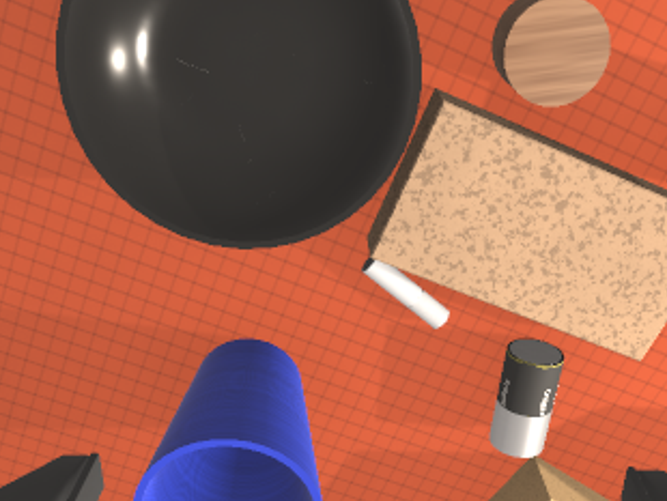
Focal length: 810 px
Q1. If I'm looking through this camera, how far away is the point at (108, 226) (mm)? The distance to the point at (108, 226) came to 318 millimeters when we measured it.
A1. 318 millimeters from the camera.

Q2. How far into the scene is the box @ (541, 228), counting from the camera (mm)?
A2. The camera is 296 millimeters from the box @ (541, 228).

